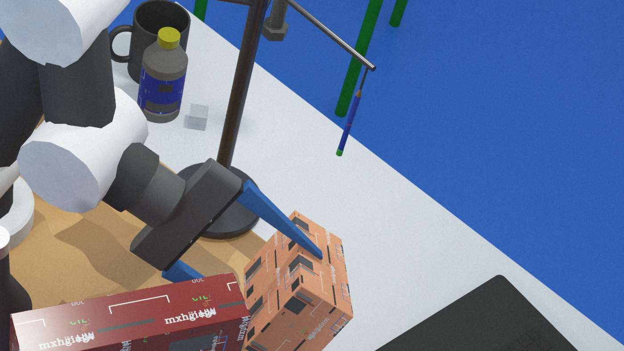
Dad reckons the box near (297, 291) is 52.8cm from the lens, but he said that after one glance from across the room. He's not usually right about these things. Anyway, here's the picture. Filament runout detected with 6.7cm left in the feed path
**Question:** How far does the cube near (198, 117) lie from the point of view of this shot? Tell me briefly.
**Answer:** The distance from the camera to the cube near (198, 117) is 158.1cm.

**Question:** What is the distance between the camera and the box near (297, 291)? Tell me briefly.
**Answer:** The box near (297, 291) is at a depth of 118.6cm.

